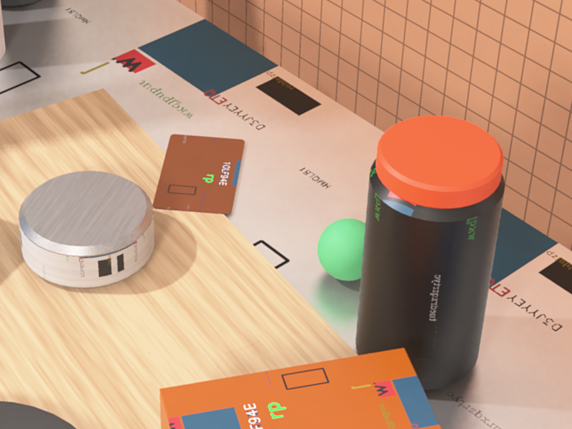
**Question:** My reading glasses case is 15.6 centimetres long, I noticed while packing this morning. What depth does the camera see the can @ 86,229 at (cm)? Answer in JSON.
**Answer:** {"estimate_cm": 90.9}

